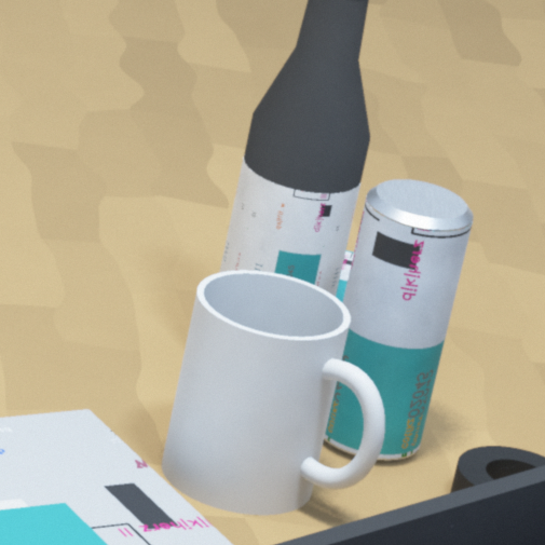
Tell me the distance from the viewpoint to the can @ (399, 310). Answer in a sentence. The can @ (399, 310) is at a depth of 1.97m.
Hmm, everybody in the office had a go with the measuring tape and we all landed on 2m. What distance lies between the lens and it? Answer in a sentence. The camera sees the can @ (399, 310) at a depth of 2m.
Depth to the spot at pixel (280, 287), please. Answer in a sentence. The spot at pixel (280, 287) is at a depth of 1.99m.
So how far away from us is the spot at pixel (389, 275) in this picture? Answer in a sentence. The spot at pixel (389, 275) is at a depth of 1.99m.
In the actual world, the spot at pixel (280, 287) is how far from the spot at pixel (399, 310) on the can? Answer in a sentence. Measured point to point, the spot at pixel (399, 310) on the can and the spot at pixel (280, 287) are 0.06m apart.
